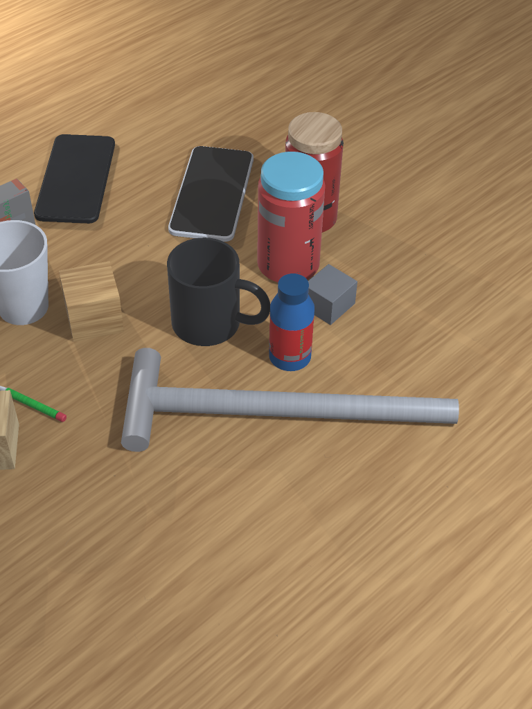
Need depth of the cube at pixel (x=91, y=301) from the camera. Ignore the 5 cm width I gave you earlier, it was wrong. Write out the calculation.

Actual size ~ 5.4 cm
Endpoints: (65, 306), (118, 295)
Size in the image = sqrt((118 - 65)**2 + (306 - 295)**2) = 54 px
Focal length ~ 1080 px
Distance from the camera = focal length * actual size / size in the image = 1080 * 5.4 / 54 = 108.0 cm
